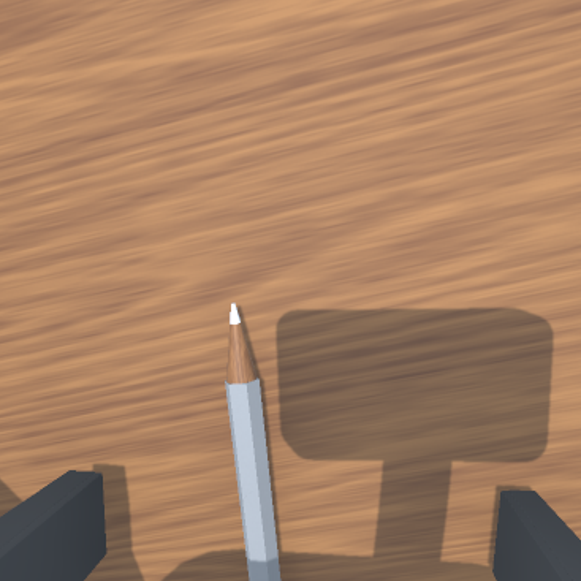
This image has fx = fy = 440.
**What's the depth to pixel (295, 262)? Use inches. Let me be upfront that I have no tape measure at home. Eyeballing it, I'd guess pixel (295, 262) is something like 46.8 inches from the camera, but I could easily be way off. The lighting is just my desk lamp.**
4.3 inches

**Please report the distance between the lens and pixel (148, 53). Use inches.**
4.4 inches

